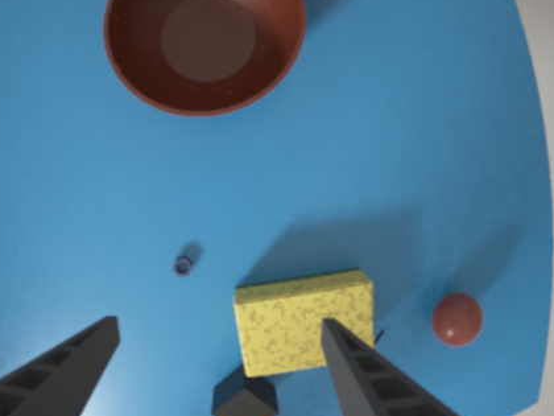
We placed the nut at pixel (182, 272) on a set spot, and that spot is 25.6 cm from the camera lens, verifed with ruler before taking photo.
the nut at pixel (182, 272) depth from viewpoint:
25.6 cm
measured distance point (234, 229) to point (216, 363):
11 cm
